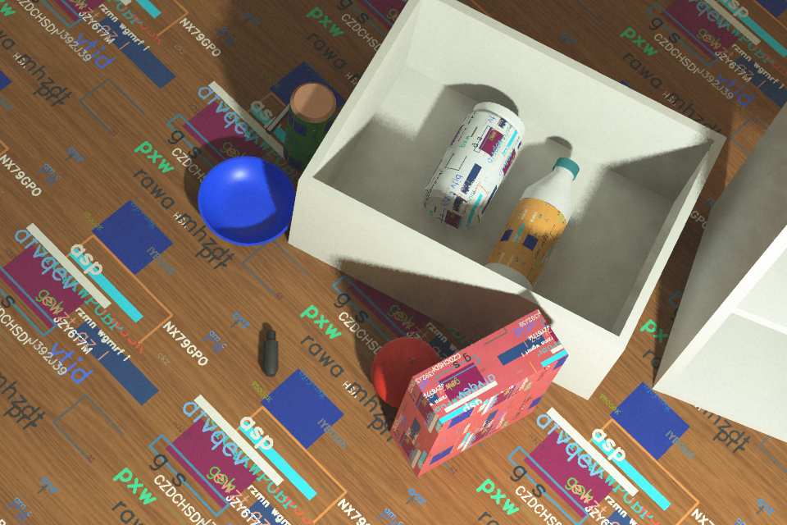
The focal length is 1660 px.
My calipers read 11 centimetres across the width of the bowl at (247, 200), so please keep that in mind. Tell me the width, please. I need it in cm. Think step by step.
Real size ≈ 11.0 cm (as stated)
Answer: 11.0 cm
